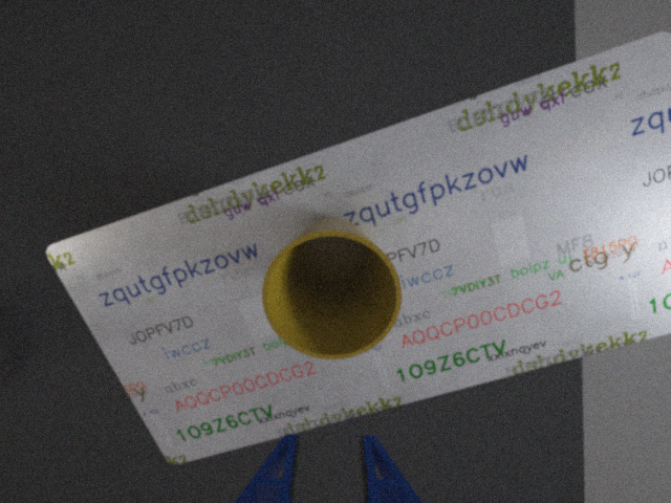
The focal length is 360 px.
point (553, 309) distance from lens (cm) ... 30
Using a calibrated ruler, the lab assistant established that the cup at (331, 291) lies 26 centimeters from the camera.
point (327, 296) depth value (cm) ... 25
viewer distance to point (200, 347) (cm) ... 30
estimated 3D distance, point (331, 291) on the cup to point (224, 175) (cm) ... 11
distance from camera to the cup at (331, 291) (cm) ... 26
